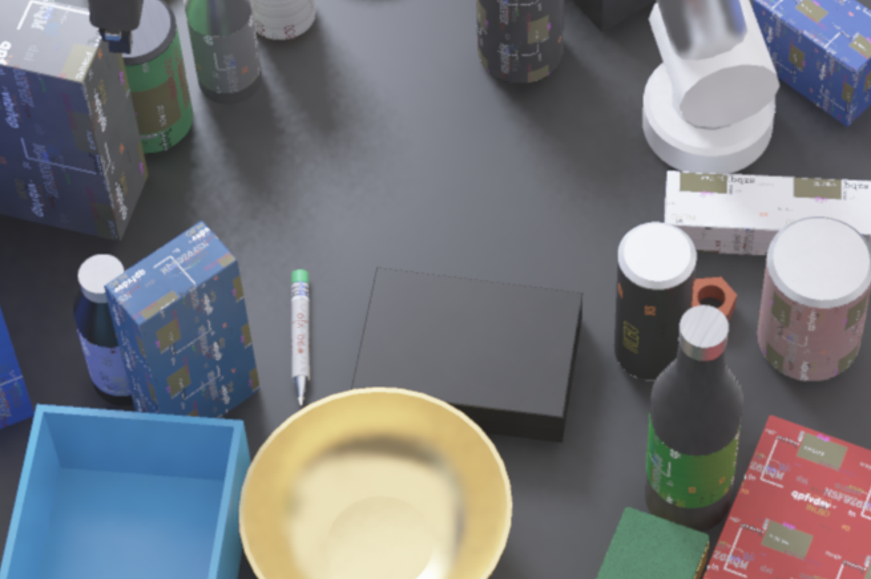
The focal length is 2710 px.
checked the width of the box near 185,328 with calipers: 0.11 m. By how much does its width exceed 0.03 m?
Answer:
It works out to 0.08 m.
